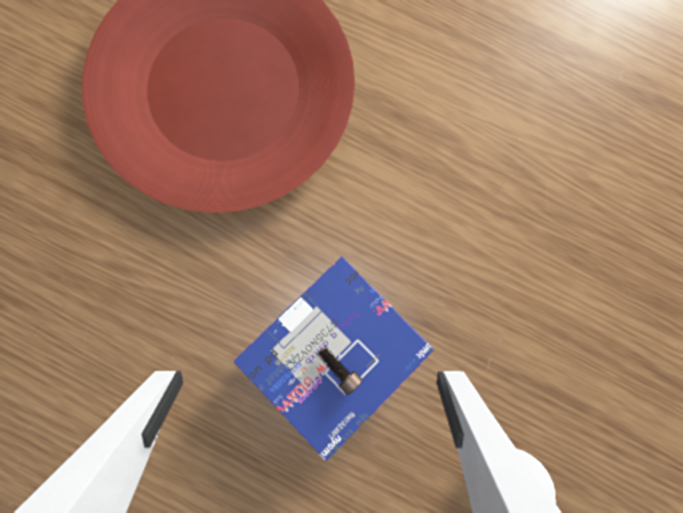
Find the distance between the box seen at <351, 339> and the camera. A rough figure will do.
Approx. 36 cm.

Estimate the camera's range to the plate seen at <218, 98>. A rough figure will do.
Approx. 44 cm.

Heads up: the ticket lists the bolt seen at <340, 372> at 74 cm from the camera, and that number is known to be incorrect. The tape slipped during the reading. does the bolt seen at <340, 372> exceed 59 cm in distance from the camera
No.

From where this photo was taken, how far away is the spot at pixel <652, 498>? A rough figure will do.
Approx. 40 cm.

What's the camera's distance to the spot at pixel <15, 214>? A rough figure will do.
Approx. 42 cm.

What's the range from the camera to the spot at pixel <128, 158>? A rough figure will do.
Approx. 42 cm.

